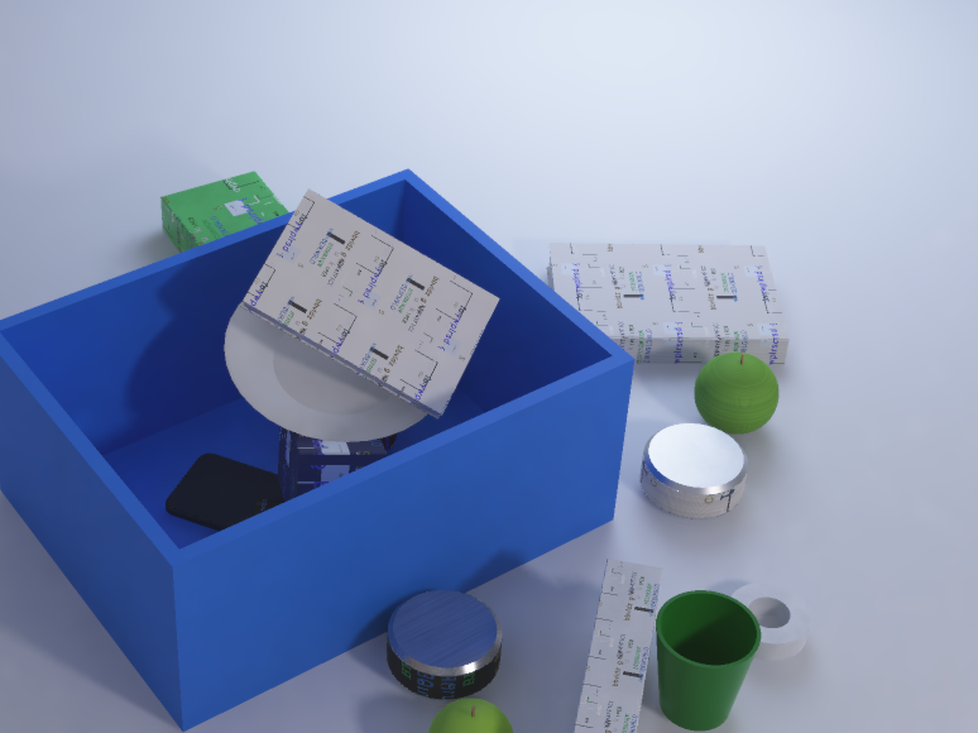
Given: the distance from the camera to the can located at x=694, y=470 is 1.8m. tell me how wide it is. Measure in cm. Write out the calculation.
Depth ≈ 180.0 cm (as stated)
Edges: (643, 462), (745, 479)
Span in pixels = √((745 - 643)² + (479 - 462)²) = 103 px
Focal length ≈ 1990 px
Physical span = depth · span in pixels / focal length = 180.0 · 103 / 1990 = 9.3 cm
